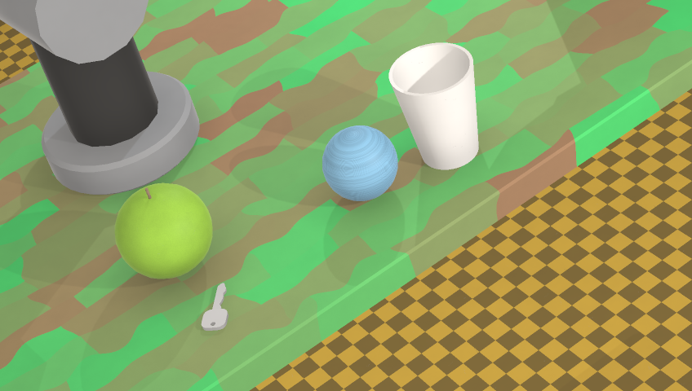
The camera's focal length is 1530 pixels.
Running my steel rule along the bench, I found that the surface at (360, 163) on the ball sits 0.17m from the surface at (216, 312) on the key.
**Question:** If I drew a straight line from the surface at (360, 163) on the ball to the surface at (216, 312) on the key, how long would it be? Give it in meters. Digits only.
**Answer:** 0.17

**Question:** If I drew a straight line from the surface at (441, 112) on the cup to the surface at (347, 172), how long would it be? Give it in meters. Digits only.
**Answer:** 0.09

